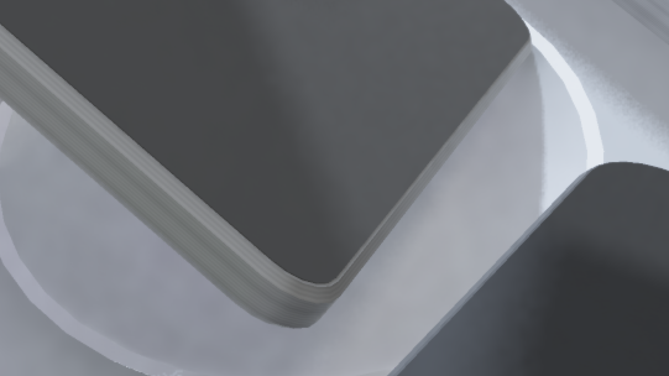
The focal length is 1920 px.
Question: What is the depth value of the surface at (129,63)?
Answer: 259mm

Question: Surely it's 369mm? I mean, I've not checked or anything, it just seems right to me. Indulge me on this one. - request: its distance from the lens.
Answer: 259mm

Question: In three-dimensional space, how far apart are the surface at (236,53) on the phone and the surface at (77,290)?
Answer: 78mm

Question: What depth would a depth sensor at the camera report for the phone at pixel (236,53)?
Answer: 282mm

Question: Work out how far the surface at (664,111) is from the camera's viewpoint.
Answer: 390mm

